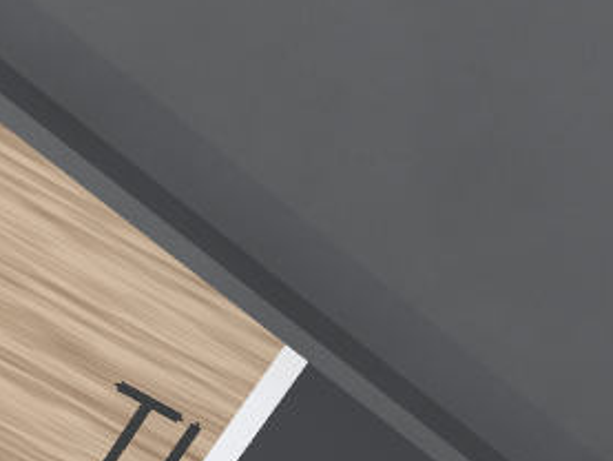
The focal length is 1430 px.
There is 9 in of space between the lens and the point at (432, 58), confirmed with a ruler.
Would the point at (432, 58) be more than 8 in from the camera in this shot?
Yep.

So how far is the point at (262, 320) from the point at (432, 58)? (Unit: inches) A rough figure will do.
About 2 in.

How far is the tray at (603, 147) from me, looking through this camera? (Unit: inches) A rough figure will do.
About 9 in.

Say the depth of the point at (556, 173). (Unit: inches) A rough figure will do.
About 9 in.

